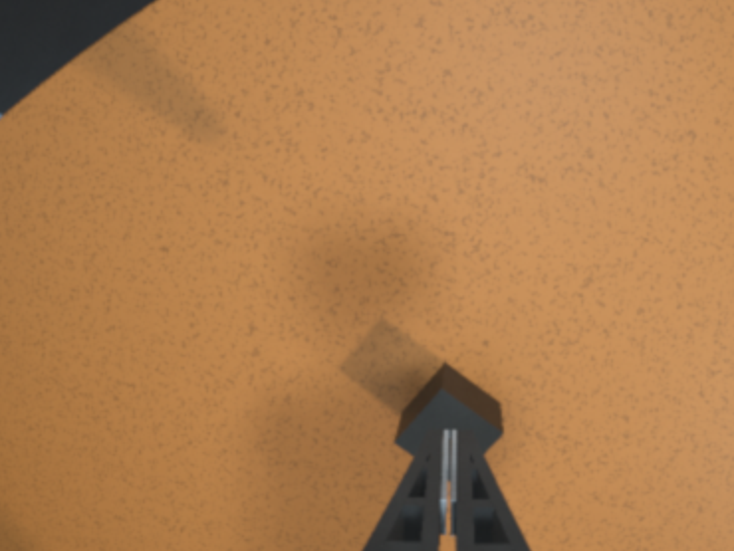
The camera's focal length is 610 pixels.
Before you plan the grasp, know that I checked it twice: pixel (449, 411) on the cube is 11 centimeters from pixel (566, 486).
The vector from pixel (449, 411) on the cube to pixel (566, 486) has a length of 11 centimeters.
